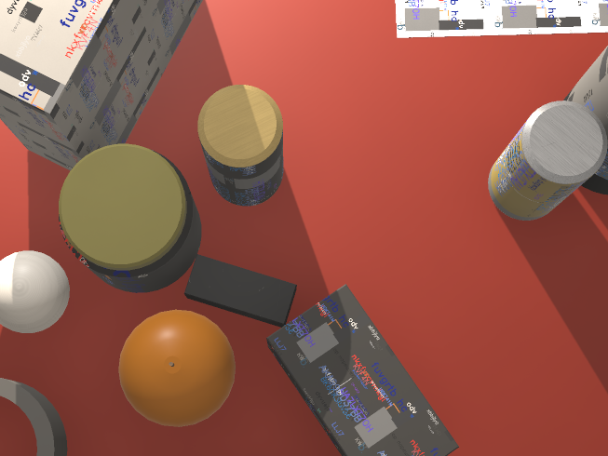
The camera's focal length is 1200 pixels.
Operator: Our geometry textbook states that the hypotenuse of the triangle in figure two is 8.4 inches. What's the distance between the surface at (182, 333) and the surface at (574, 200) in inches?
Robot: around 11.9 inches
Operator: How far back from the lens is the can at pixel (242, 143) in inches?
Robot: around 29 inches
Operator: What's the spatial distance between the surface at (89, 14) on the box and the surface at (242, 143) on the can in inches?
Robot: around 4.8 inches
